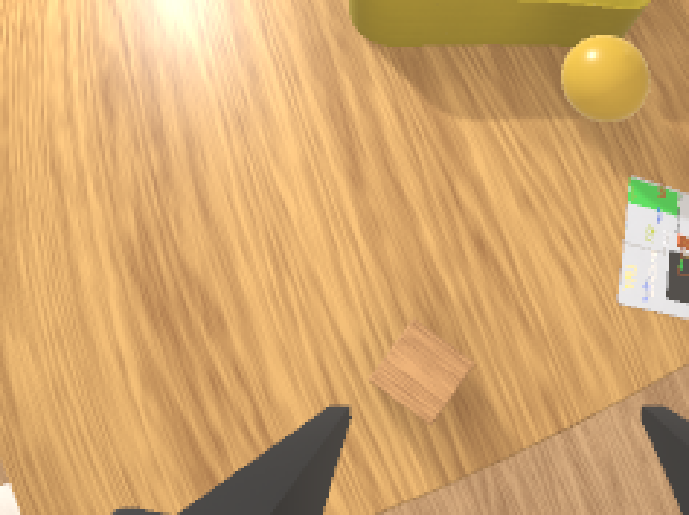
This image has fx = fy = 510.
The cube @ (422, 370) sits 23.6 cm from the camera.
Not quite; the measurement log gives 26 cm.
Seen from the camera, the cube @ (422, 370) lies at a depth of 26 cm.
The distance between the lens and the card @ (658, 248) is 30.5 cm.
